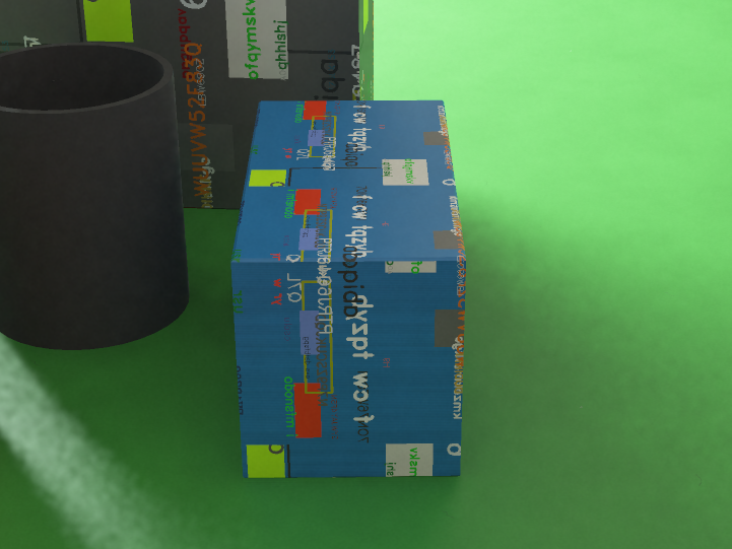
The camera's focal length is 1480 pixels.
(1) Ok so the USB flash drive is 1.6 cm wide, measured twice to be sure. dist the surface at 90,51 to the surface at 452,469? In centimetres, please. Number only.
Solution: 20.4
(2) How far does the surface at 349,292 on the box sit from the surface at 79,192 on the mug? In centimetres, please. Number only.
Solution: 11.6
